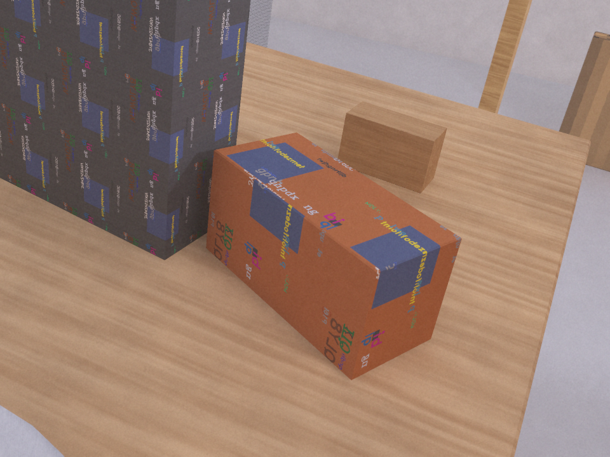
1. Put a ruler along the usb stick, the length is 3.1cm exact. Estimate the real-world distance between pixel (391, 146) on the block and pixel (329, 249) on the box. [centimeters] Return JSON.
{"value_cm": 21.3}
